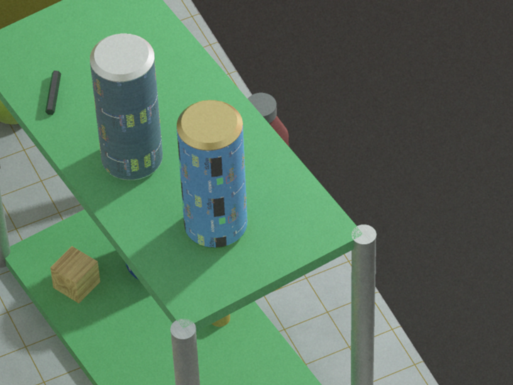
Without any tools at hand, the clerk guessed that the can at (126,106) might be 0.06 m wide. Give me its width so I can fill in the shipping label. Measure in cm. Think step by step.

Distance ≈ 206.9 cm
Endpoints: (95, 109), (157, 104)
Span in pixels = √((157 − 95)² + (109 − 104)²) = 62 px
Focal length ≈ 2490 px
Real span = distance × span in pixels / focal length = 206.9 × 62 / 2490 = 5.2 cm
